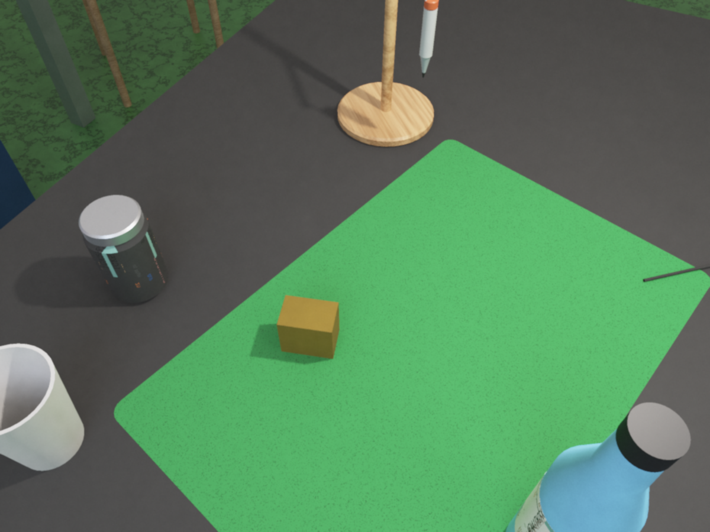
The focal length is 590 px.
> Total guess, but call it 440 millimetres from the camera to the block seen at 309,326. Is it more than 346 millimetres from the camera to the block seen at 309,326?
Yes
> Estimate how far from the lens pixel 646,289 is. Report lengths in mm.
636 millimetres
